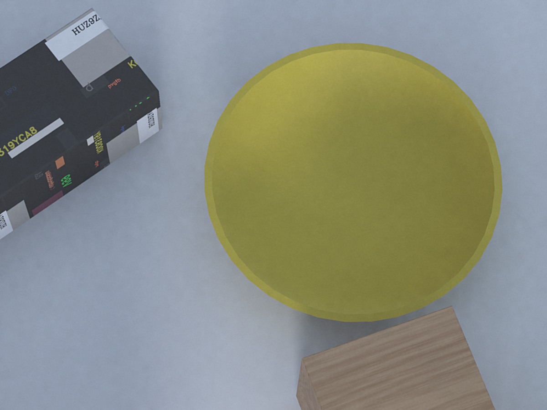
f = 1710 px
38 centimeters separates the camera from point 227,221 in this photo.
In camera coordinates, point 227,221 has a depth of 38 centimeters.
